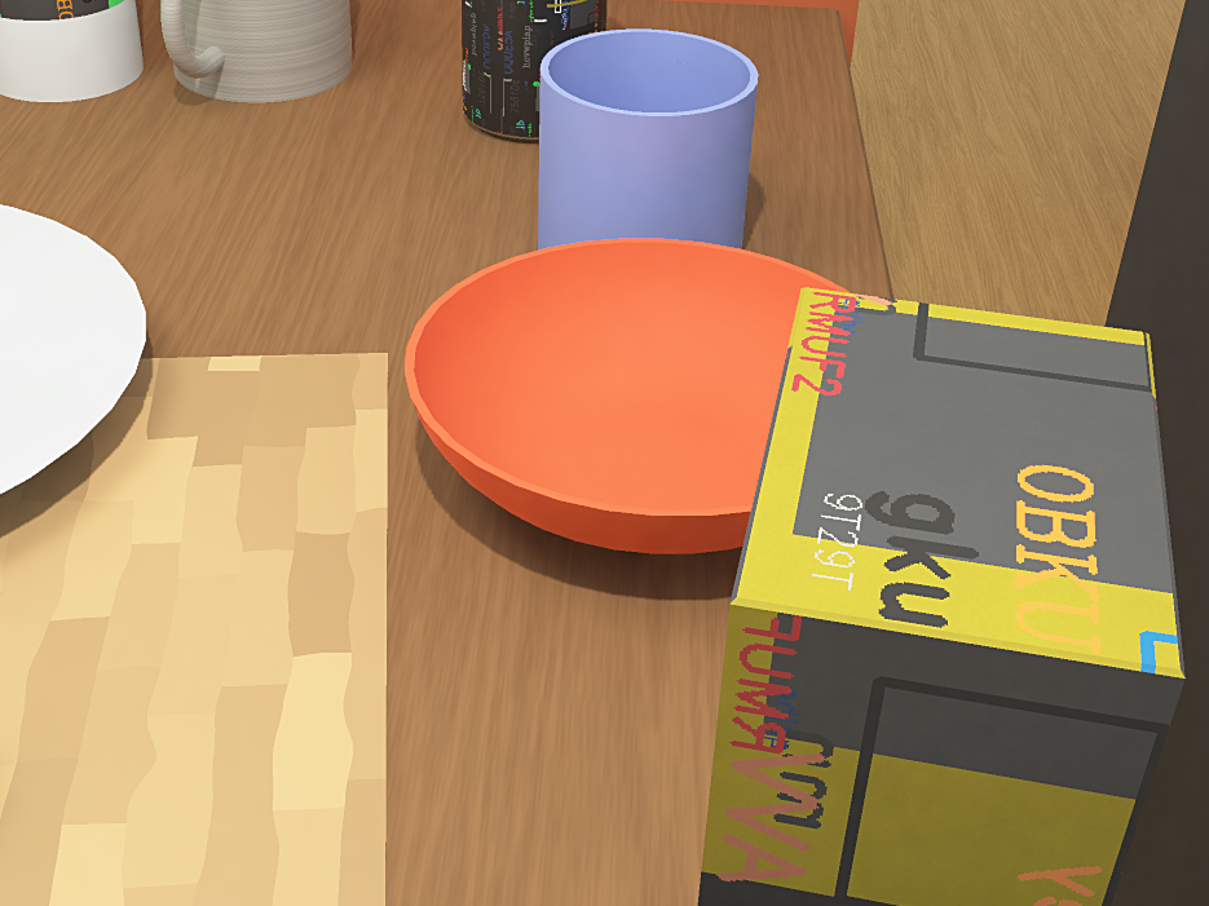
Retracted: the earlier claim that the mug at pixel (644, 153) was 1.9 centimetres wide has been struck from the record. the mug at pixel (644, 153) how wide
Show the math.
Depth: about 64.5 cm
Edges: (539, 140), (751, 140)
Apparent size = 751 - 539 = 212 px
Focal length: about 1680 px
True size = depth * apparent size / focal length = 64.5 * 212 / 1680 = 8.1 cm
